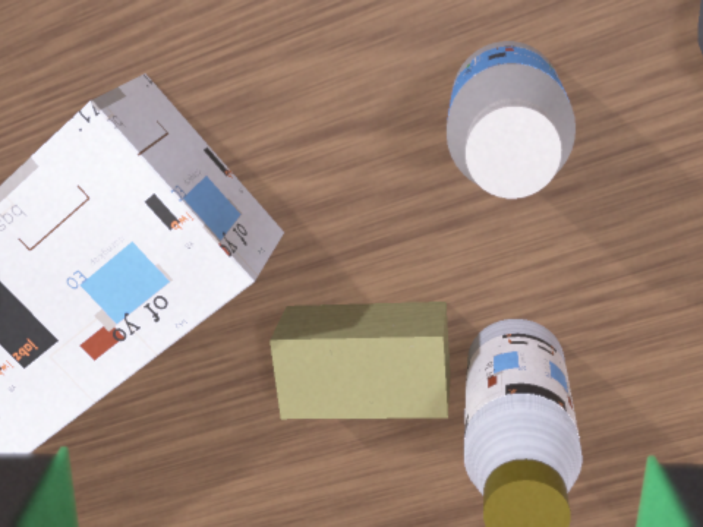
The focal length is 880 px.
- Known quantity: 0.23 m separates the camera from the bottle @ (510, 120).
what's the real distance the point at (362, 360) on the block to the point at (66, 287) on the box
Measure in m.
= 0.106
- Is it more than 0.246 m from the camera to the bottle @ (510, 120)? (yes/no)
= No
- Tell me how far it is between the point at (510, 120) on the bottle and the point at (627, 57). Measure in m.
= 0.088
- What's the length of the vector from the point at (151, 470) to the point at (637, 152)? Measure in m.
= 0.241
